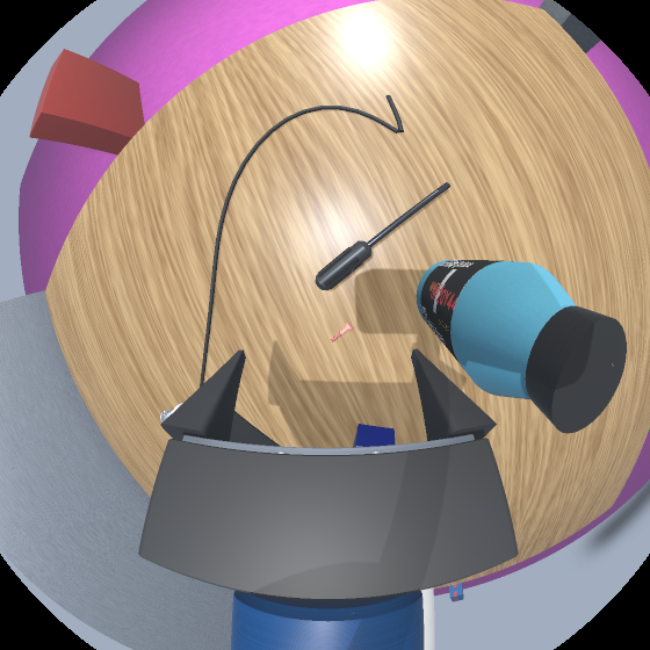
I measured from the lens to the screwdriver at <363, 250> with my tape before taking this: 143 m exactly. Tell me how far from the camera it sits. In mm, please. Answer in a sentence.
I think there's been a mix-up: it looks like 143 mm, not 143 m.

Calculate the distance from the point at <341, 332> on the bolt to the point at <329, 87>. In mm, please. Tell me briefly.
Close to 188 mm.

